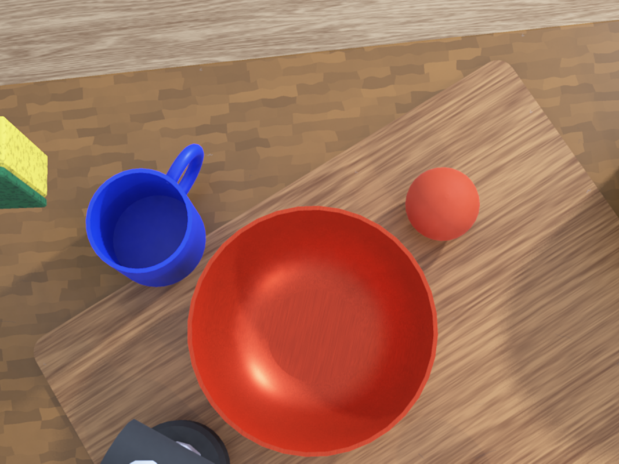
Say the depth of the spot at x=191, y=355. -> The spot at x=191, y=355 sits 66.2 cm from the camera.
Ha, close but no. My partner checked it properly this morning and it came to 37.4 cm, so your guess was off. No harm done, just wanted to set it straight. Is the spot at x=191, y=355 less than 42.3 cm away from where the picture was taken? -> Yes
